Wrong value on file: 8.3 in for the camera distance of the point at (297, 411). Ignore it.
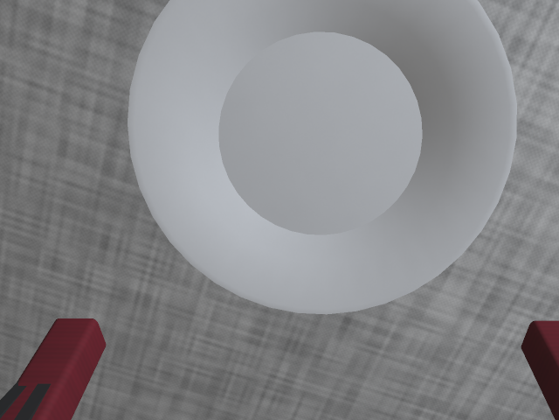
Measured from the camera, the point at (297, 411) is 10.4 in away.
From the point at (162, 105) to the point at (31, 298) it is 5.4 in.
